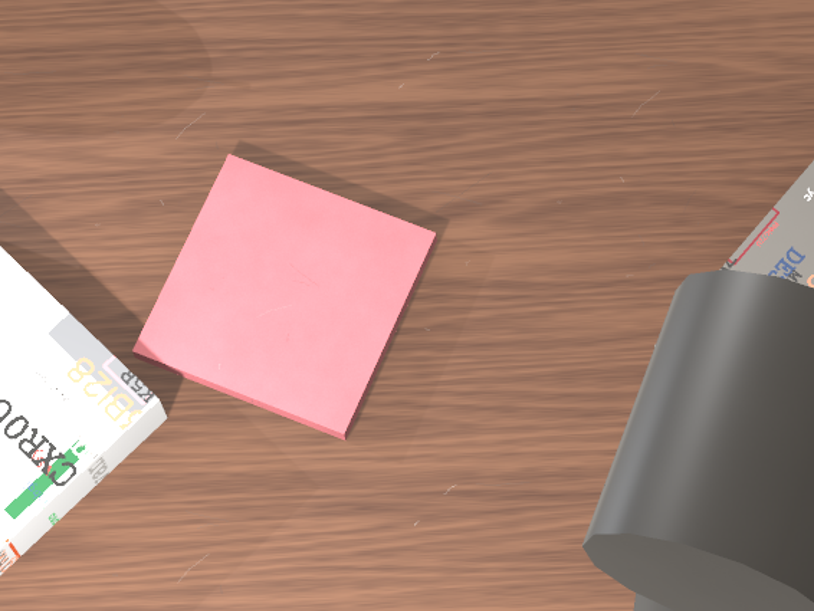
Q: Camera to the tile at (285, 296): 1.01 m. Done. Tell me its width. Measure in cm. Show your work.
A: Depth = 101.0 cm (given)
Opposite edges: (180, 253), (391, 337)
Apparent span = sqrt((391 - 180)^2 + (337 - 253)^2) = 227 px
Focal length: about 2970 px
Actual span = depth * apparent span / focal length = 101.0 * 227 / 2970 = 7.7 cm
